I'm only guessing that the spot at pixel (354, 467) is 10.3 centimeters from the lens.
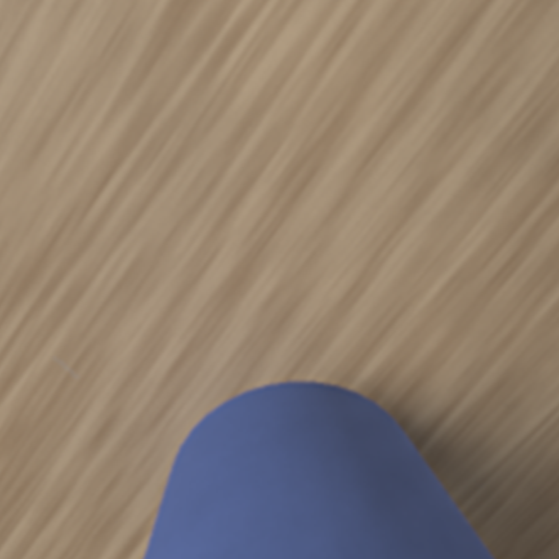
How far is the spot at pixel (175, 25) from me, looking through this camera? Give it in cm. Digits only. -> 14.2
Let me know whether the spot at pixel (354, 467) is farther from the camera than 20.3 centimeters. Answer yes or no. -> No
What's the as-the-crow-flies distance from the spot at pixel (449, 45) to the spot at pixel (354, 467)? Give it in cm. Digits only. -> 7
